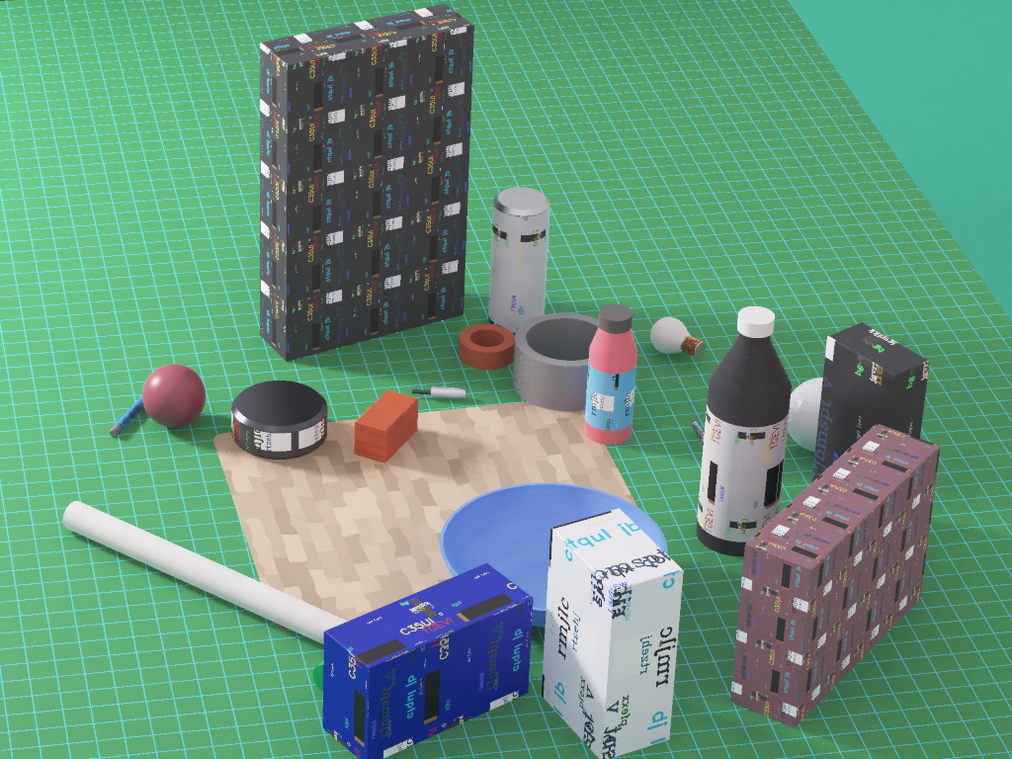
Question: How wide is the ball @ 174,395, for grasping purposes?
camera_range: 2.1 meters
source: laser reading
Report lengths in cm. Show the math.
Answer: Depth = 210.0 cm (your figure)
Edge pixels: (142, 395), (205, 395)
Span in pixels = 205 - 142 = 63 px
Focal length ≈ 3160 px
Real span = depth × span in pixels / focal length = 210.0 × 63 / 3160 = 4.2 cm
